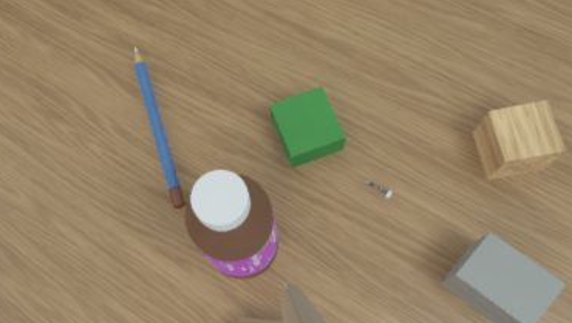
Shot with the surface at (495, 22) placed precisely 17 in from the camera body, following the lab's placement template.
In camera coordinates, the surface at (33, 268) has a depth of 15 in.
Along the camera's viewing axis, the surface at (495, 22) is 17 in out.
